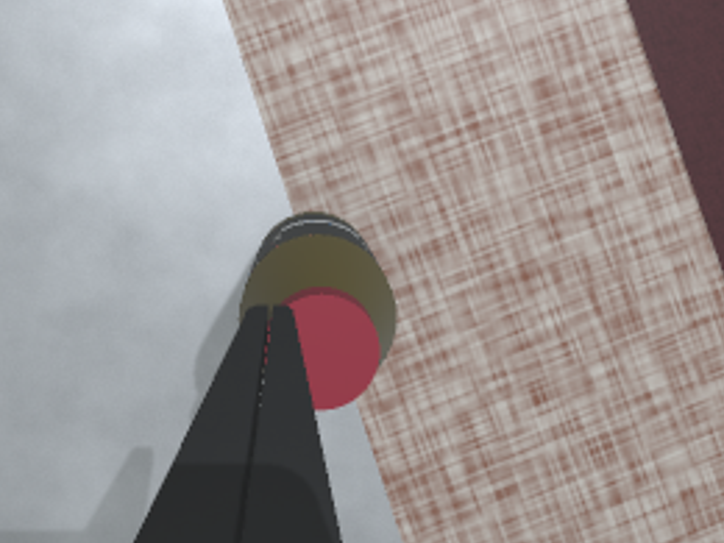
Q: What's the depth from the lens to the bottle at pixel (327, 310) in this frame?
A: About 251 mm.
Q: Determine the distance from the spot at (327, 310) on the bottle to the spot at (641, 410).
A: About 217 mm.
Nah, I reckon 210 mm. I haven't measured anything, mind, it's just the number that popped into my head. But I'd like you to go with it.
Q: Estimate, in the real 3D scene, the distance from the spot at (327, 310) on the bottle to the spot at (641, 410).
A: About 217 mm.
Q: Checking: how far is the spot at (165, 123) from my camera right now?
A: About 389 mm.
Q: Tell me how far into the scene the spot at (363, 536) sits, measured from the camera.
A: About 419 mm.
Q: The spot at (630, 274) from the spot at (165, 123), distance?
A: About 203 mm.
